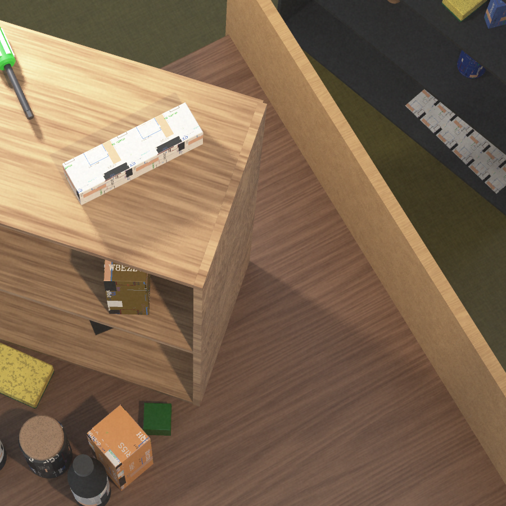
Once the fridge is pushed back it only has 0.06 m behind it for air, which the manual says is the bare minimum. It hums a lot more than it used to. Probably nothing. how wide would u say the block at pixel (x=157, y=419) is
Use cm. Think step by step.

Depth ≈ 247.2 cm
Opposite edges: (143, 418), (171, 419)
Apparent size = √((171 - 143)² + (419 - 418)²) = 28 px
Focal length ≈ 1540 px
Actual size = depth × apparent size / focal length = 247.2 × 28 / 1540 = 4.5 cm
